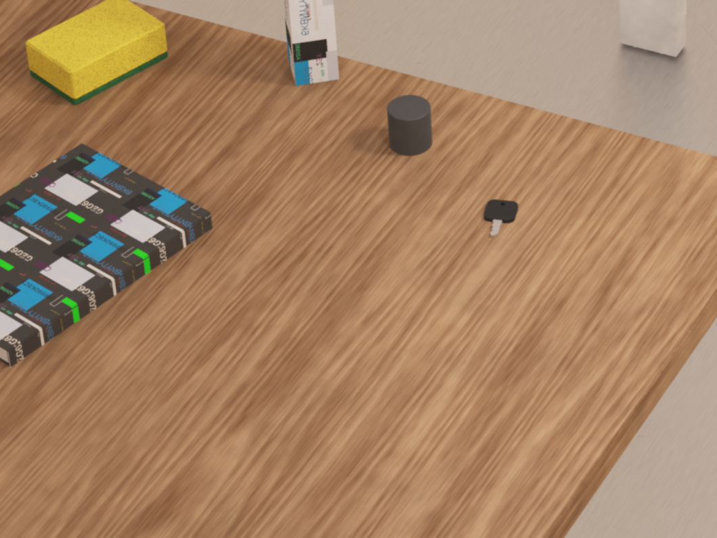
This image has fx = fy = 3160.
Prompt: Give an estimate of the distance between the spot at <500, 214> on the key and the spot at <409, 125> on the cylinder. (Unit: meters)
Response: Around 0.13 metres, point to point.

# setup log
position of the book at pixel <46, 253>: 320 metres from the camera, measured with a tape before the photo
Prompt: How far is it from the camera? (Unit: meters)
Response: About 2.71 metres, going by the photo. Is 320 metres a typo?

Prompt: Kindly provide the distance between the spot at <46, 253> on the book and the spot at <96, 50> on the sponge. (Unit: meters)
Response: They're about 0.27 metres apart.

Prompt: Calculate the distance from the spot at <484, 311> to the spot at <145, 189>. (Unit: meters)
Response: Around 0.34 metres, point to point.

